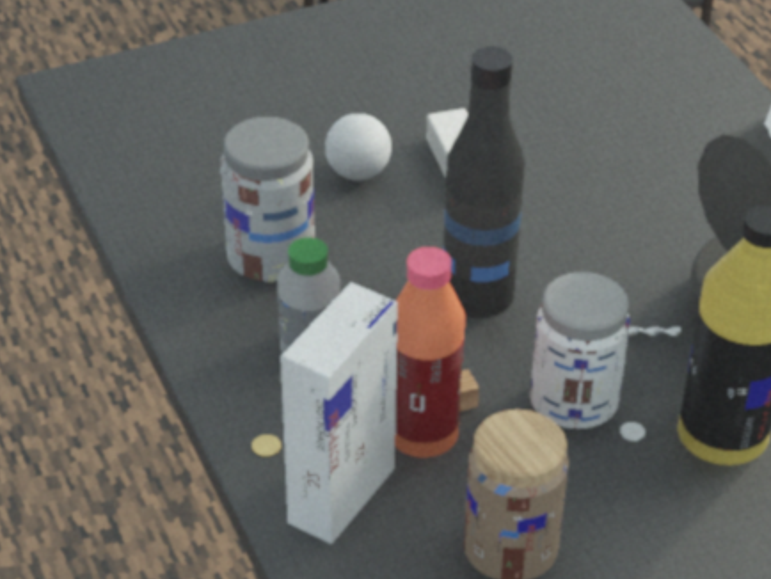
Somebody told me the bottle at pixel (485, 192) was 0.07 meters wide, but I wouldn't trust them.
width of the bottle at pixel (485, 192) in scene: 0.06 meters
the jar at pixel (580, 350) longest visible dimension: 0.12 meters
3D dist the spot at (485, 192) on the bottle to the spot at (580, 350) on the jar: 0.15 meters
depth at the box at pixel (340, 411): 1.24 meters
